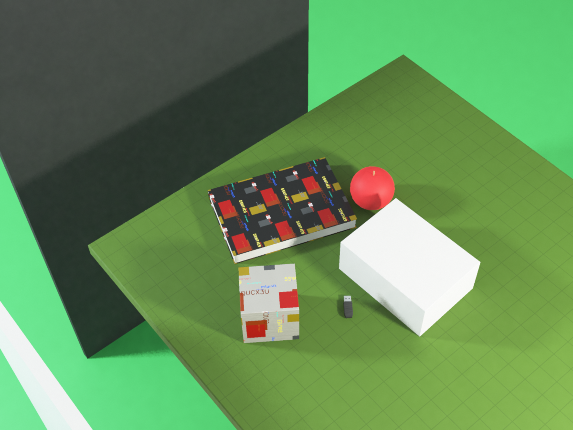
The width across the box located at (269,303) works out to 0.09 meters.
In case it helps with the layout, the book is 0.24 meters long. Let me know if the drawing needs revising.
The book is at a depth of 1.56 meters.
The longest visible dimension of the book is 0.24 meters.
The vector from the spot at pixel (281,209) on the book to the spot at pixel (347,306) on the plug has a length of 0.23 meters.
